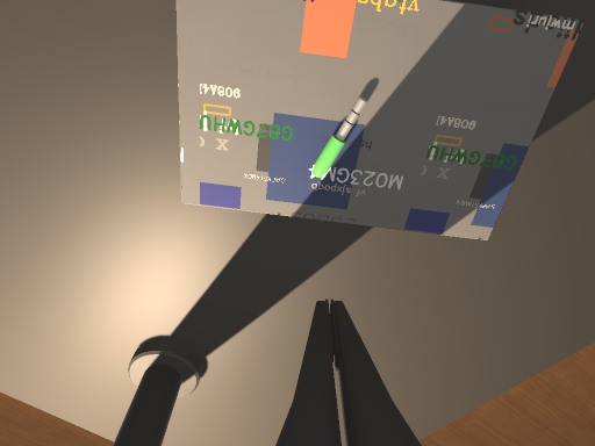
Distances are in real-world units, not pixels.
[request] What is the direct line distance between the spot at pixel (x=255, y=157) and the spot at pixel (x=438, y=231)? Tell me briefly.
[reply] roughly 15.1 cm
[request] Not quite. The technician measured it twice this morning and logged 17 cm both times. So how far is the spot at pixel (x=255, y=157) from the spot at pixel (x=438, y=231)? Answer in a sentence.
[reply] It comes to 17 cm.
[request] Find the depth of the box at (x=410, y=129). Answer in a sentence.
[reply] That's 29.6 cm.
